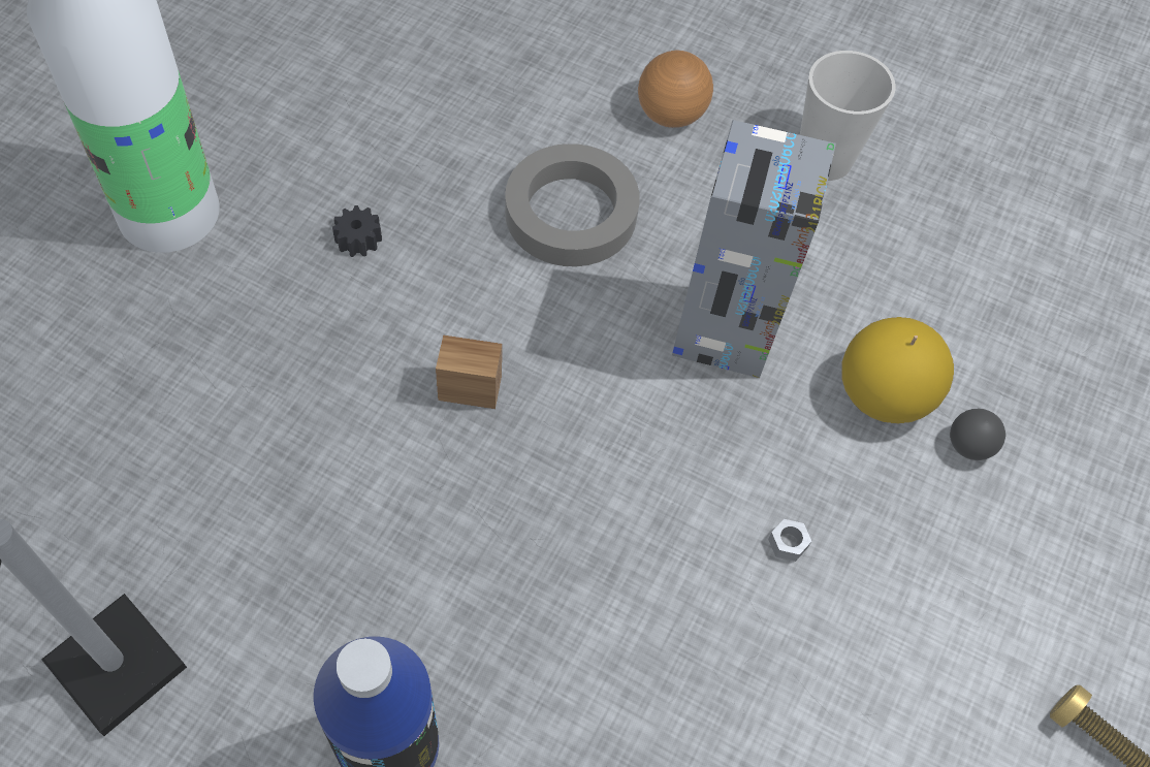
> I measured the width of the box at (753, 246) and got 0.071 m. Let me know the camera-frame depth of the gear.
1.009 m
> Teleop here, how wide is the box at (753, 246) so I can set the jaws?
0.071 m
